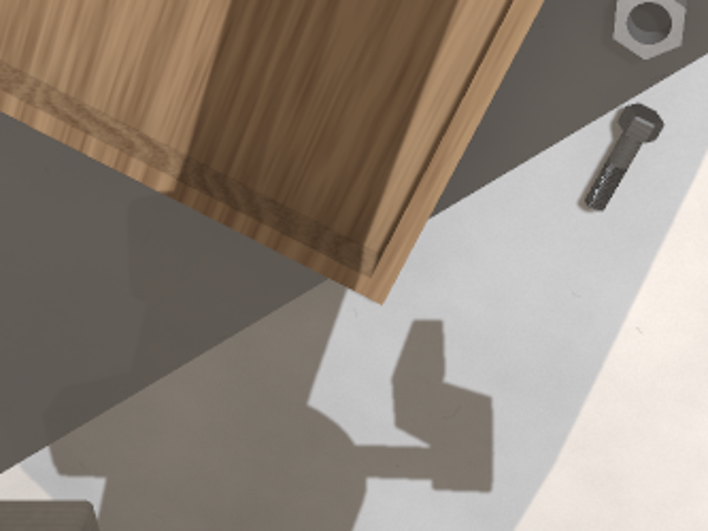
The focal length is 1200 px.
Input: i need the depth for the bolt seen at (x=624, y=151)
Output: 0.295 metres
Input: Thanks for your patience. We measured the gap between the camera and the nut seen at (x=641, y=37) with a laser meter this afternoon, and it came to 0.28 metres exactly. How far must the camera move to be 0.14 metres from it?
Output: 0.14 metres
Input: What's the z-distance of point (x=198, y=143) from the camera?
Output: 0.334 metres
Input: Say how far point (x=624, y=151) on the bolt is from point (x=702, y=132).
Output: 0.021 metres
